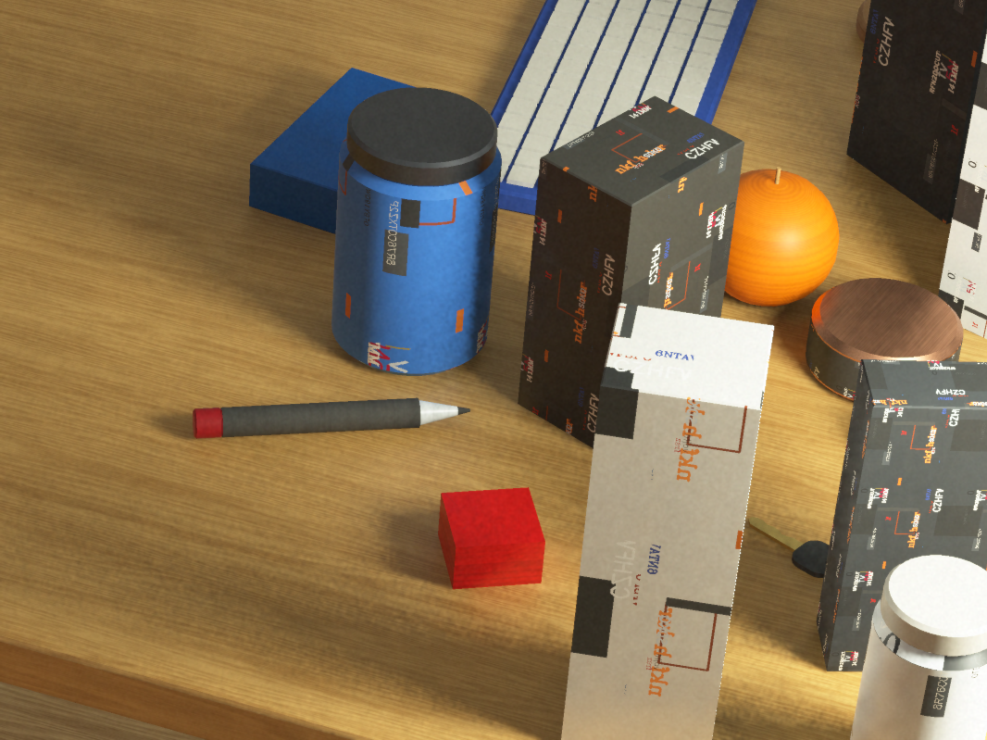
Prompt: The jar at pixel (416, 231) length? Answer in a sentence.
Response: The true length of the jar at pixel (416, 231), not its pixel size, is 0.16 meters.

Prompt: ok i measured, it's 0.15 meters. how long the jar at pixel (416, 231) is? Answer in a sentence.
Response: Along its longest axis, the jar at pixel (416, 231) measures 0.15 meters.

